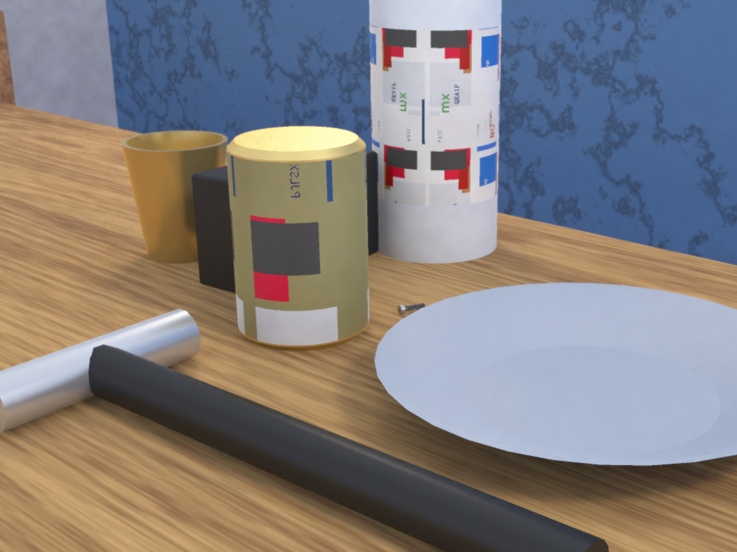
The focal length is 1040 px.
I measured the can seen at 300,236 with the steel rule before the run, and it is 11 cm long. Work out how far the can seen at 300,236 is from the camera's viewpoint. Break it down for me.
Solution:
Physical size = 11.0 cm (your figure)
Endpoints: (294, 126), (305, 350)
Apparent size = sqrt((305 - 294)^2 + (350 - 126)^2) = 224 px
Distance from the camera = focal length * physical size / apparent size = 1040 * 11.0 / 224 = 51.1 cm
